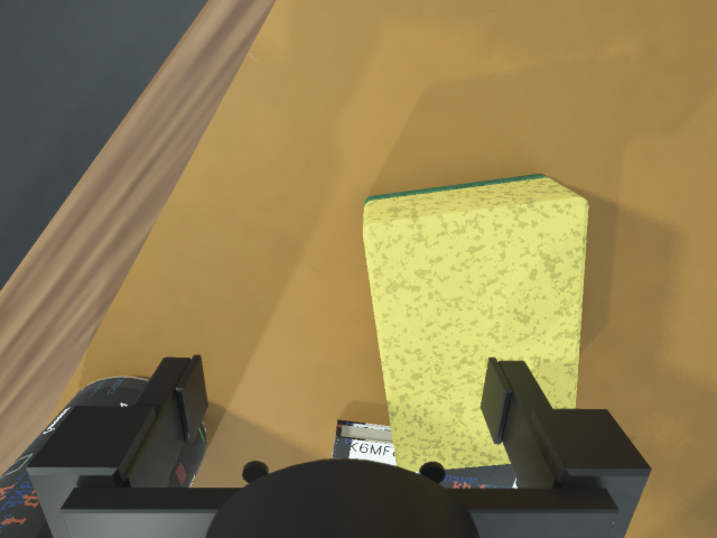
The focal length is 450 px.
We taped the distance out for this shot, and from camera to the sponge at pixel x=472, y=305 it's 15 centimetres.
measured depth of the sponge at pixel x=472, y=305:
15 centimetres
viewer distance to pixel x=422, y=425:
17 centimetres
